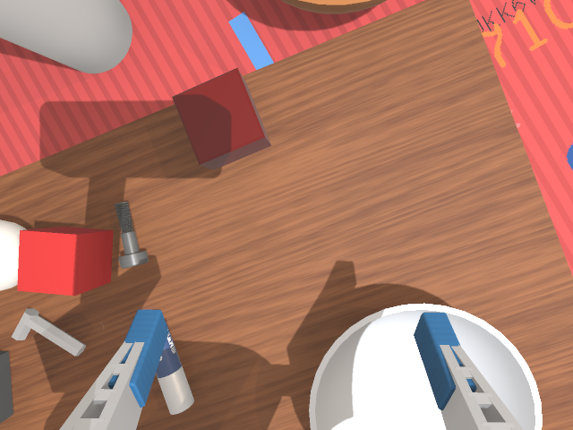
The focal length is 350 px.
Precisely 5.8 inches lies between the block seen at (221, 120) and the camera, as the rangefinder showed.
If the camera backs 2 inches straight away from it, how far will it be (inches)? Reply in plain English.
It works out to 7.8 inches.
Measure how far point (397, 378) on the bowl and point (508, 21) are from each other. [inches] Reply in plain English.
Straight line: 6.8 inches.
